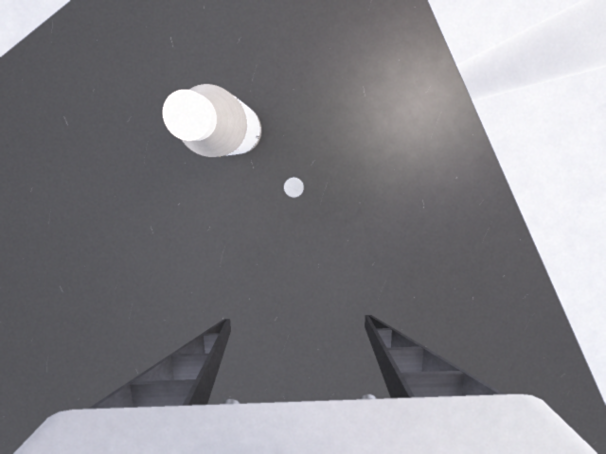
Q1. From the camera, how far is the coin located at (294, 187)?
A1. 360 mm

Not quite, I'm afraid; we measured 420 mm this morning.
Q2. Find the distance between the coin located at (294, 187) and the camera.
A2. 420 mm

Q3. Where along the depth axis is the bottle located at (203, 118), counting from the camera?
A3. 221 mm

